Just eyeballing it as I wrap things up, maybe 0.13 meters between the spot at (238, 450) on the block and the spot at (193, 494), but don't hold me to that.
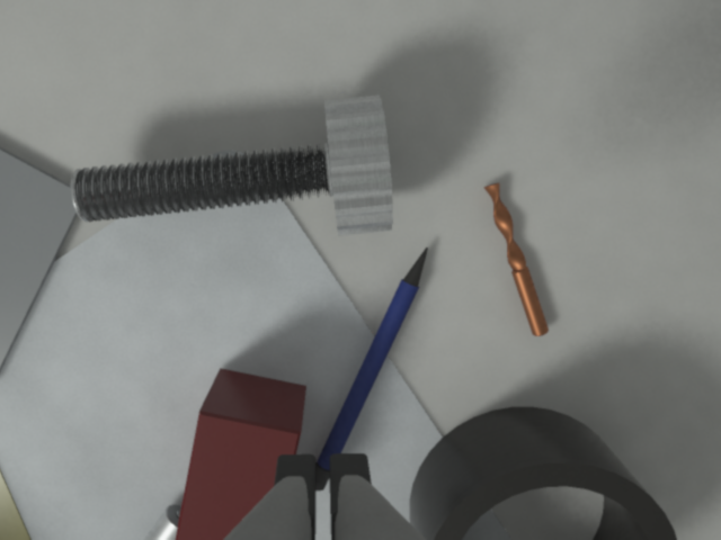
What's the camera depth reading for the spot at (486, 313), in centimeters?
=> 27.1cm.
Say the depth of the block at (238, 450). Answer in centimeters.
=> The depth is 23.1cm.
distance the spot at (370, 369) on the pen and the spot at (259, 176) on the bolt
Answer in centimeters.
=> About 9.2cm apart.
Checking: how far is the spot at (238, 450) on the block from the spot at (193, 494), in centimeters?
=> It's about 2.4cm.
